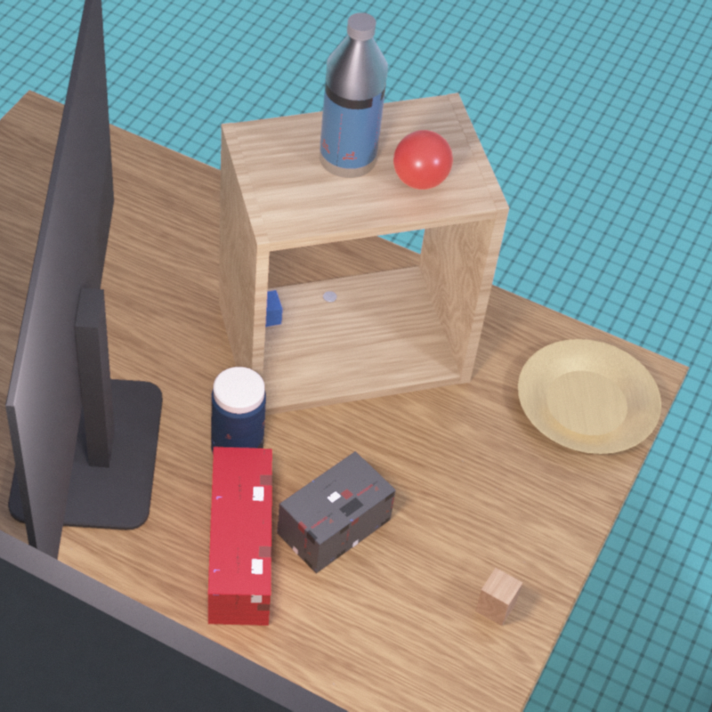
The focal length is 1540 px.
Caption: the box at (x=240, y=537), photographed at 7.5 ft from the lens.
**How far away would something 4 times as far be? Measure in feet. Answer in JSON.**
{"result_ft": 30}

